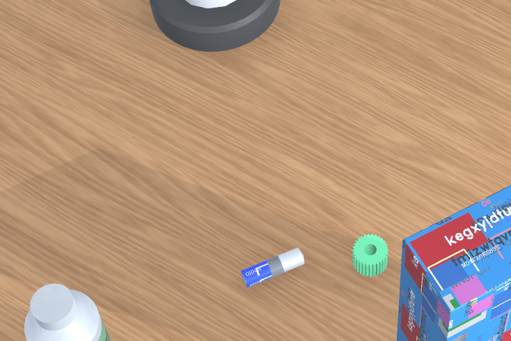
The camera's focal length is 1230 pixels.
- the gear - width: 1.1 in.
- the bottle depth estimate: 33.8 in.
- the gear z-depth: 38.1 in.
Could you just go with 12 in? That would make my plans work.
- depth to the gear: 38.1 in.
